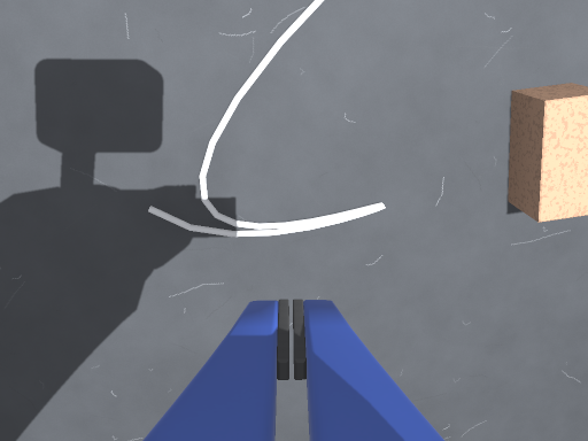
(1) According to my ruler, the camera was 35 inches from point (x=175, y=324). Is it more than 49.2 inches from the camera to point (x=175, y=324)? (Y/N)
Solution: N
